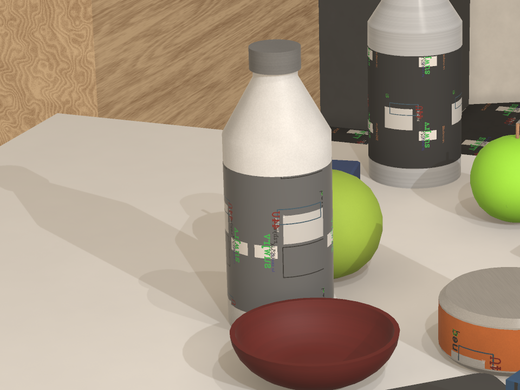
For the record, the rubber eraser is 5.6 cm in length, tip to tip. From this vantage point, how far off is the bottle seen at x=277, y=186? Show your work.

Actual span ≈ 15.1 cm
Edge pixels: (274, 39), (281, 301)
Span in the image = sqrt((281 - 274)^2 + (301 - 39)^2) = 262 px
Focal length ≈ 1850 px
Distance from the camera = focal length * actual span / span in the image = 1850 * 15.1 / 262 = 106.6 cm
